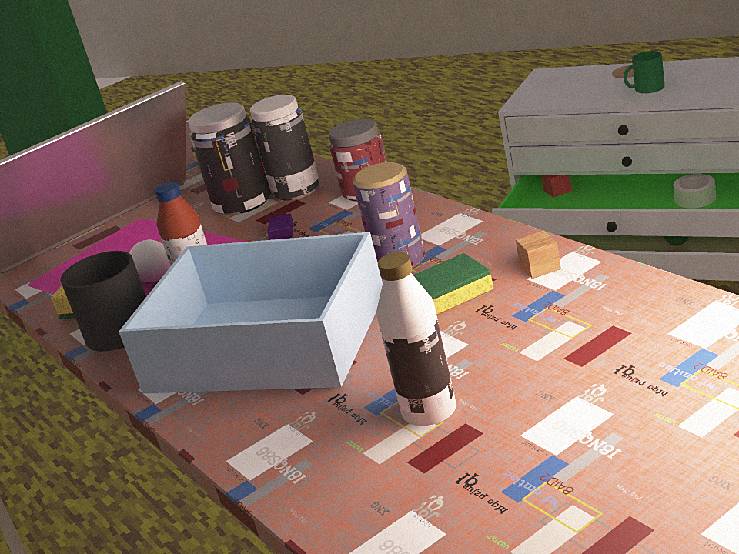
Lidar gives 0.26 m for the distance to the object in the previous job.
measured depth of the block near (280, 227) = 1.5 m
